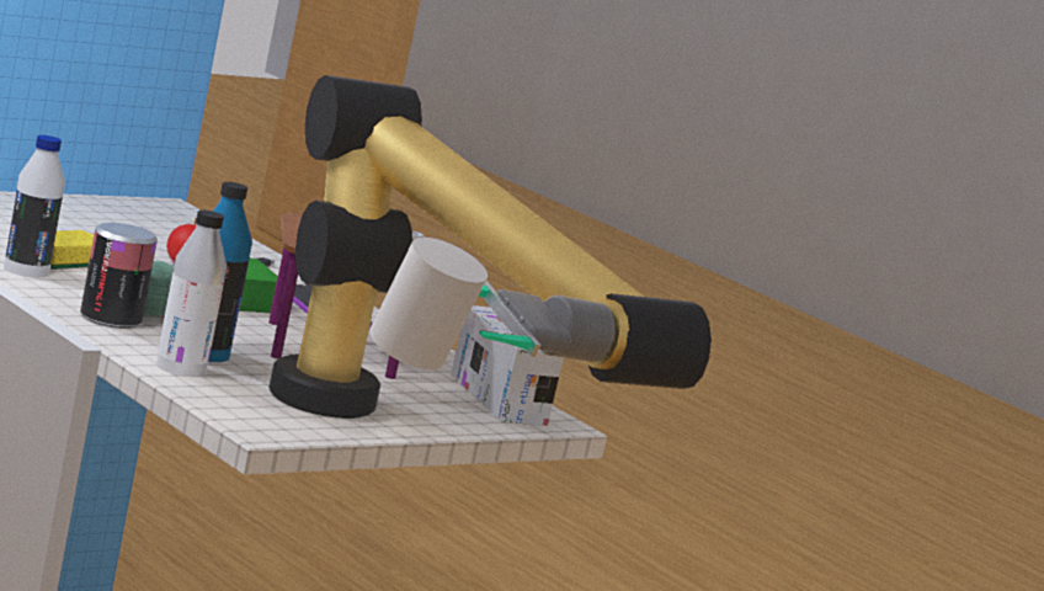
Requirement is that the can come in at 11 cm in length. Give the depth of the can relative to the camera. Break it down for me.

Real span ≈ 12.3 cm
Endpoints: (109, 327), (128, 224)
Span in pixels = √((128 − 109)² + (327 − 224)²) = 105 px
Focal length ≈ 2490 px
Distance = focal length × real span / span in pixels = 2490 × 12.3 / 105 = 291.7 cm
